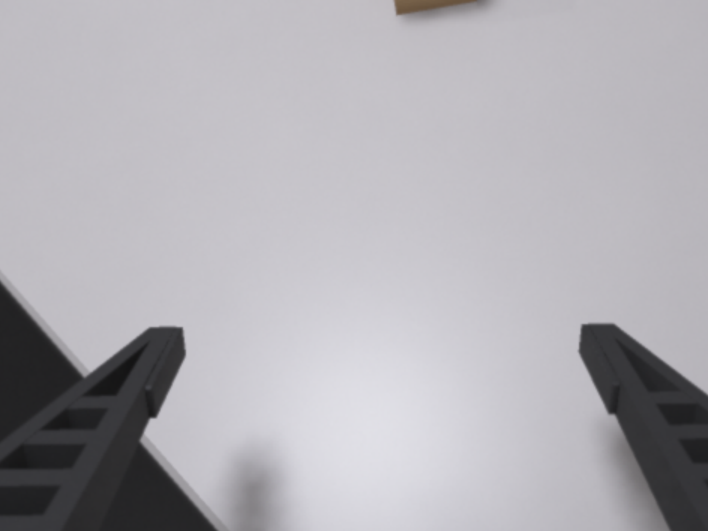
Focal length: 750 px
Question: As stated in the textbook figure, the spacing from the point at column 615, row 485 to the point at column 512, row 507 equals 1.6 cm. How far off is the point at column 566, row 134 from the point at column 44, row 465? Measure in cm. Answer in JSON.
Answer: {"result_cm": 10.9}

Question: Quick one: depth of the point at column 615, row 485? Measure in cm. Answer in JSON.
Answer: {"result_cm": 11.3}

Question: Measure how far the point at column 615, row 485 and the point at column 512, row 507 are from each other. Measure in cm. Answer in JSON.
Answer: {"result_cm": 1.6}

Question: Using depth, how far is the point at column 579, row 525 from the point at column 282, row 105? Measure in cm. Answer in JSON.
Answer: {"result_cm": 10.1}

